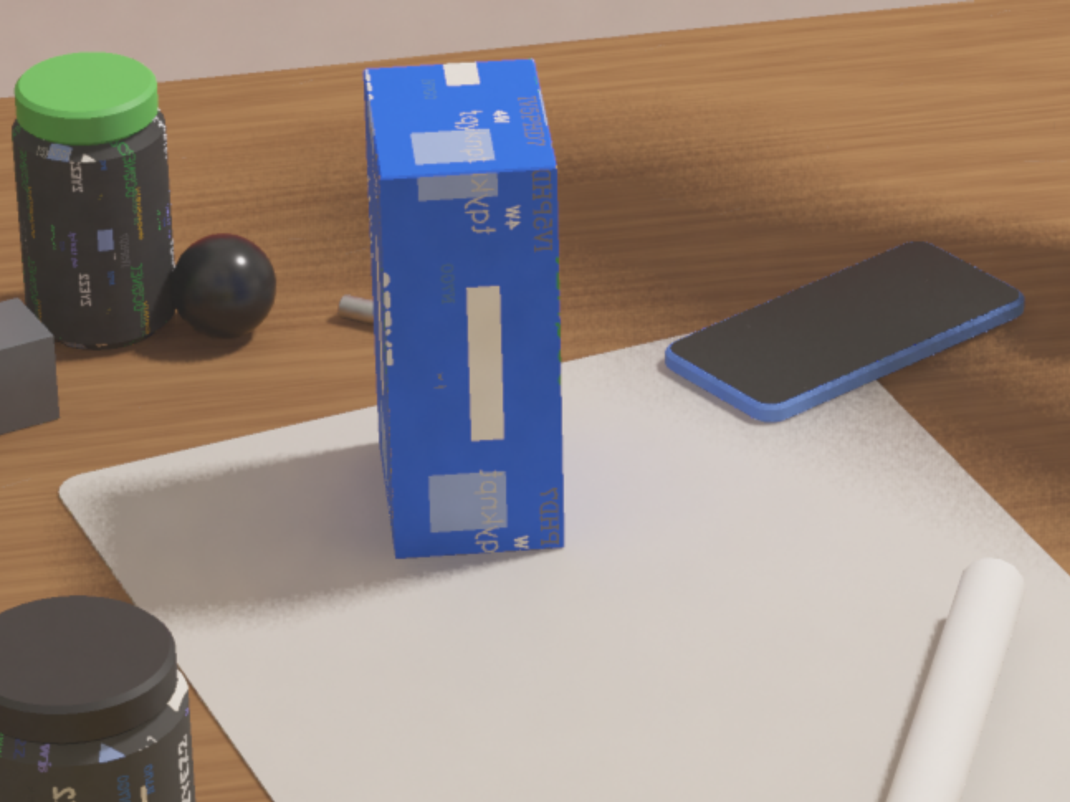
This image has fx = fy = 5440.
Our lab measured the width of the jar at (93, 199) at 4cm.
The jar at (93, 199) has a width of 4cm.
